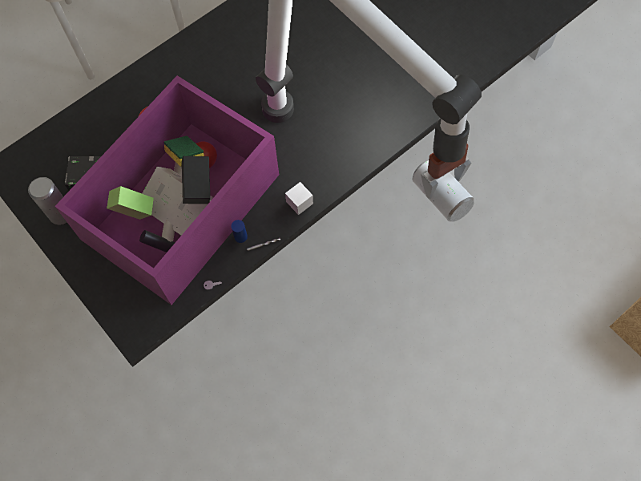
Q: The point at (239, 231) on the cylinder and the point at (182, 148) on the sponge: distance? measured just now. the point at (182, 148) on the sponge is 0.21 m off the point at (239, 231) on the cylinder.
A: 0.21 m
